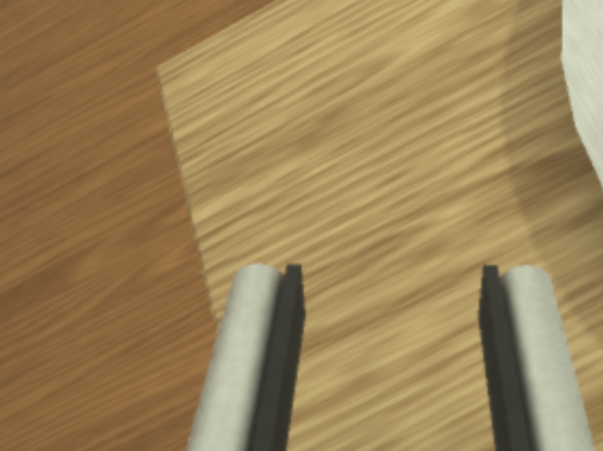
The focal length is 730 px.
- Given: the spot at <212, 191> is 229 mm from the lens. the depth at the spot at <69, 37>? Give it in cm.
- 178.3 centimeters
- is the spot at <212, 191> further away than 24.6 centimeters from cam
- Nope
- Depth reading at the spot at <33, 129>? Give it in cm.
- 167.6 centimeters
